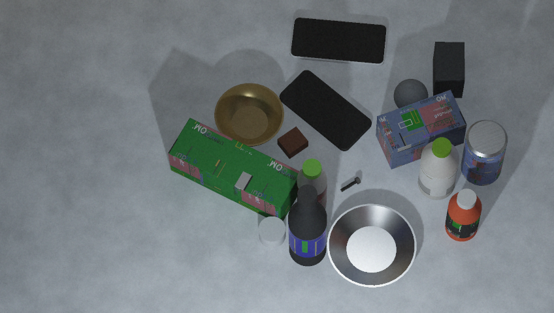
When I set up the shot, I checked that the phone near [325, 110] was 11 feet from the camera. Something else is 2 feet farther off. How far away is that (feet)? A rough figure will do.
13 feet
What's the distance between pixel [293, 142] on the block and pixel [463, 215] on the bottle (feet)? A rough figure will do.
1 foot
